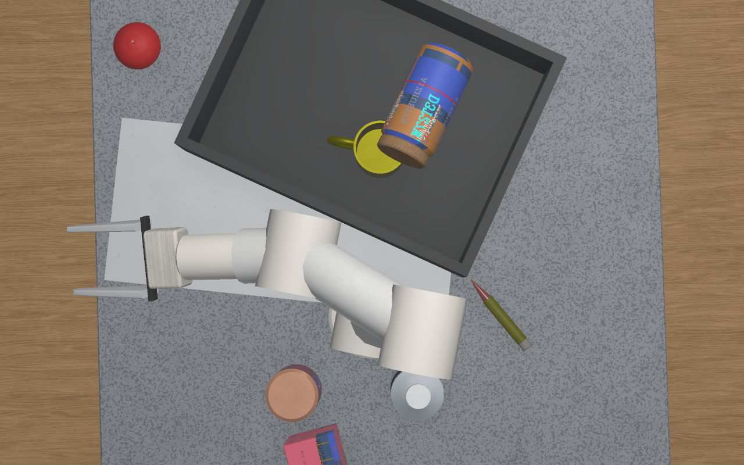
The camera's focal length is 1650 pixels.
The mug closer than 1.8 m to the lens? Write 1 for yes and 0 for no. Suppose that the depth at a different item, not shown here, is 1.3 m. 0
